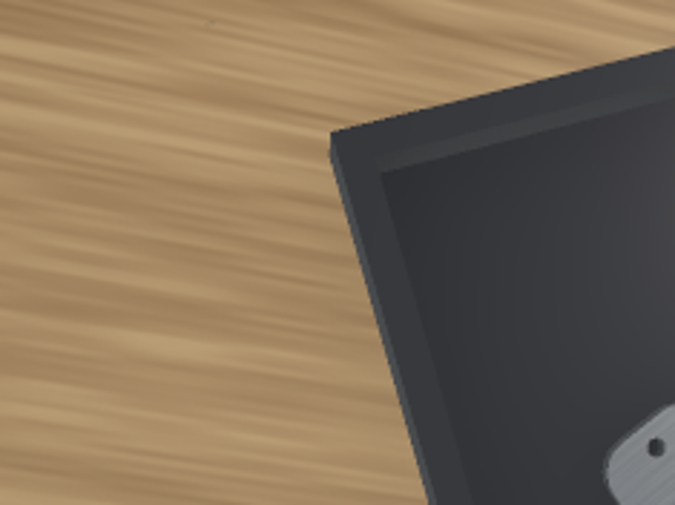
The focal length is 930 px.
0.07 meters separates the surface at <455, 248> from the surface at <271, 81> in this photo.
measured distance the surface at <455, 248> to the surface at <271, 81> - 0.07 meters
